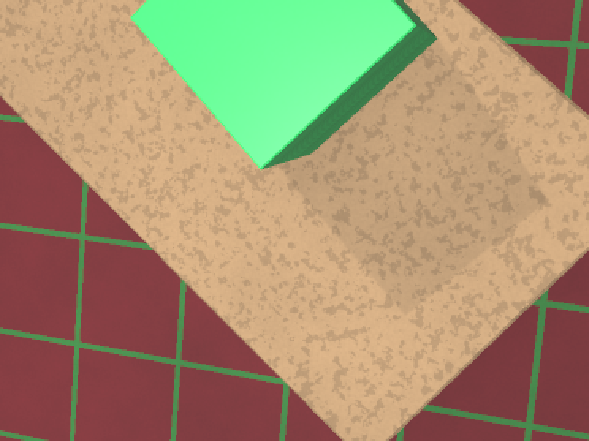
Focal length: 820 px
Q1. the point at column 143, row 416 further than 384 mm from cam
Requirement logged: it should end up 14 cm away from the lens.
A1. no

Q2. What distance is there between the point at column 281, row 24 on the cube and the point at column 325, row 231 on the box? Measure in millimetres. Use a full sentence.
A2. The segment joining the point at column 281, row 24 on the cube and the point at column 325, row 231 on the box has a length of 63 mm.

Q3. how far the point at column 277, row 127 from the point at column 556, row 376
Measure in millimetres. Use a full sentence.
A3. The point at column 277, row 127 and the point at column 556, row 376 are 165 mm apart.

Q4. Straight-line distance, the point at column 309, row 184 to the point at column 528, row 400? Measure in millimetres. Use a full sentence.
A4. From the point at column 309, row 184 to the point at column 528, row 400 it is 129 mm.

